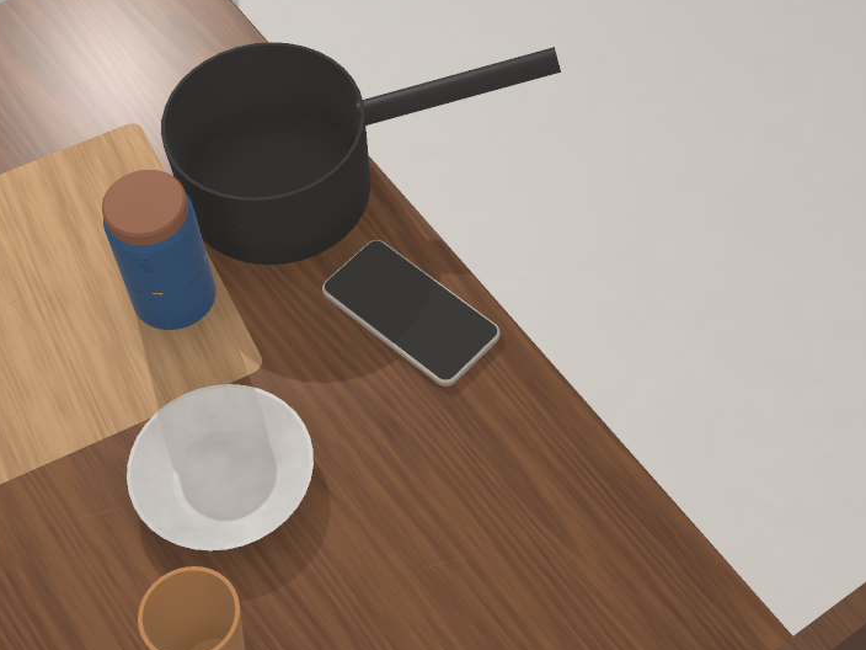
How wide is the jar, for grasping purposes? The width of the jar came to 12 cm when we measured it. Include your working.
Actual size ≈ 12.0 cm (as stated)
There's nothing to calculate: the width is 12.0 cm.
